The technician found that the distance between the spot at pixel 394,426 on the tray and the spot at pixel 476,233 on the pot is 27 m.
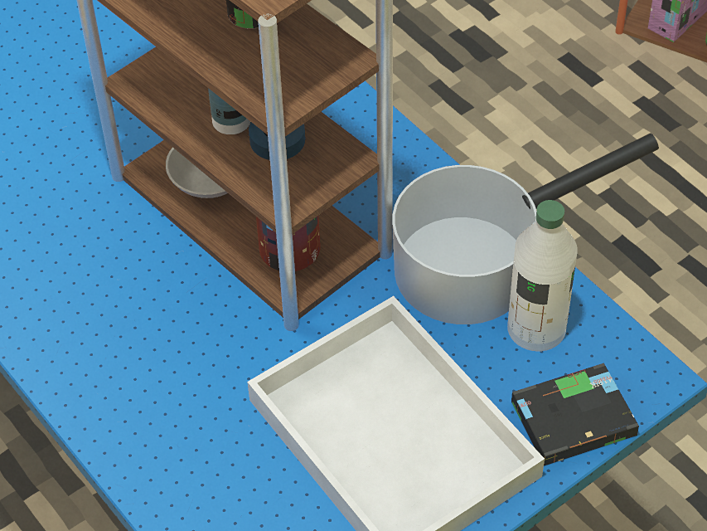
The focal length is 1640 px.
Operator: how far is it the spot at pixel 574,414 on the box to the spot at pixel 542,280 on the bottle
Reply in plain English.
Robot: Estimated: 0.16 m.
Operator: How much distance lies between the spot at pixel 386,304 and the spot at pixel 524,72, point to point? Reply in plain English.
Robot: Around 1.34 m.
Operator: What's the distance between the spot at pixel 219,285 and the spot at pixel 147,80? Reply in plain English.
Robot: My estimate is 0.26 m.
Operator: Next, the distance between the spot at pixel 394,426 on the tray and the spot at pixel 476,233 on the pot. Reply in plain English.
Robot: 27 m can't be right. It looks like about 0.3 m.
